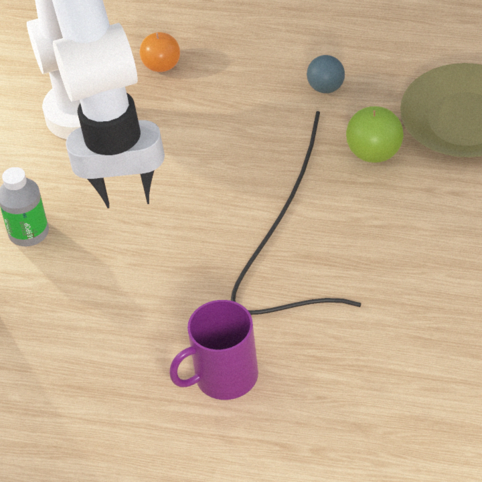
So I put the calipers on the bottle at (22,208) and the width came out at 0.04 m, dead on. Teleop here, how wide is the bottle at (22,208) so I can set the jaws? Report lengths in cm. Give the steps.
Physical size = 4.0 cm (as stated)
Answer: 4.0 cm
